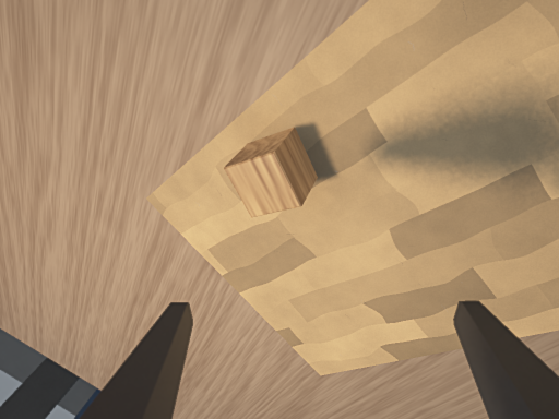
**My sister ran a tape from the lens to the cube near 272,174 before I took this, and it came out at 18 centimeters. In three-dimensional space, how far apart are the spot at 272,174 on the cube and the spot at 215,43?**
7.1 centimeters.

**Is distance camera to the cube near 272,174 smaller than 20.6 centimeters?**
Yes.

